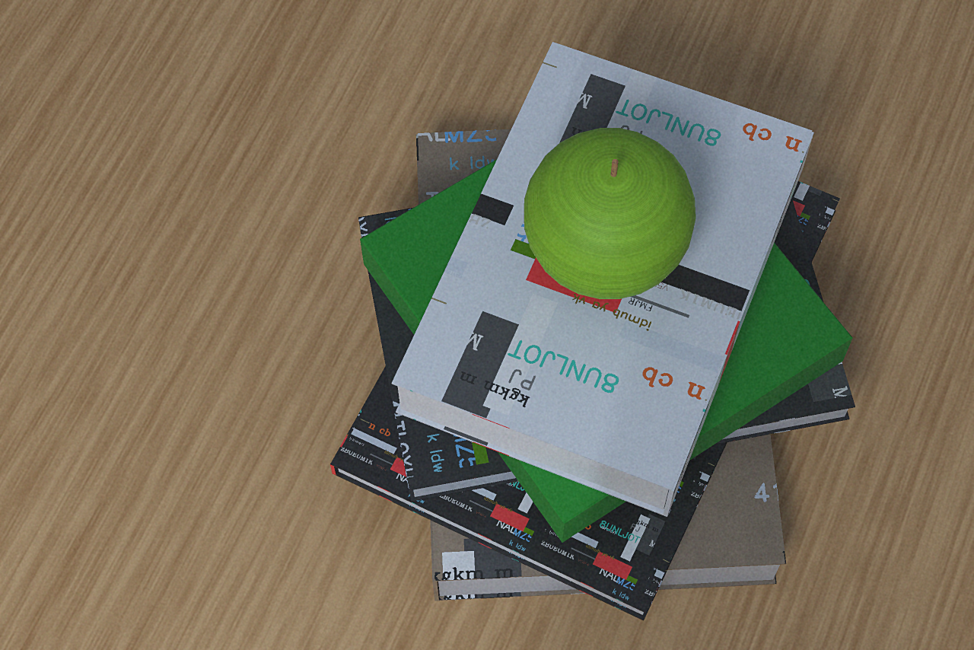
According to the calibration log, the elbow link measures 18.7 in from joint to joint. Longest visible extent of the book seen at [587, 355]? 7.4 in.
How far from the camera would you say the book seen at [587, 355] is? 30.1 in.
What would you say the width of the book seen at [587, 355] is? 5 in.
